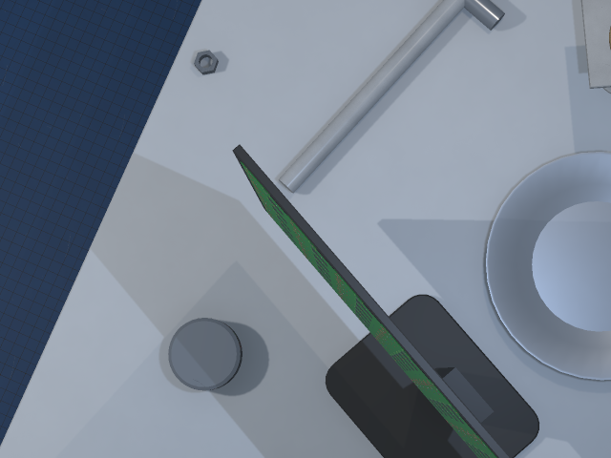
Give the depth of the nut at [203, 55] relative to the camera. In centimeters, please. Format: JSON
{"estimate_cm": 147}
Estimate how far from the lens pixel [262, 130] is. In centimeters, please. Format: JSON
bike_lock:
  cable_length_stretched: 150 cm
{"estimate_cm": 146}
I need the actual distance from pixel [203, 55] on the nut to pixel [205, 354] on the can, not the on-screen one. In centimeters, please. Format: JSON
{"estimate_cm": 37}
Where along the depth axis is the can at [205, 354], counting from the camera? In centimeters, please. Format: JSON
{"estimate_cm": 140}
